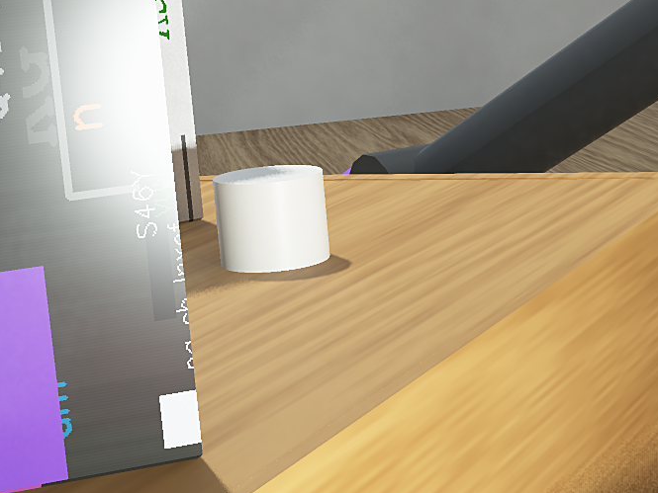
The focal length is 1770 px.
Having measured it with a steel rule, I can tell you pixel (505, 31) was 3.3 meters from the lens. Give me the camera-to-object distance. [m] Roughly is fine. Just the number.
3.3
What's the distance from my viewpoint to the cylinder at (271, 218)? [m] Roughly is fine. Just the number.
0.45
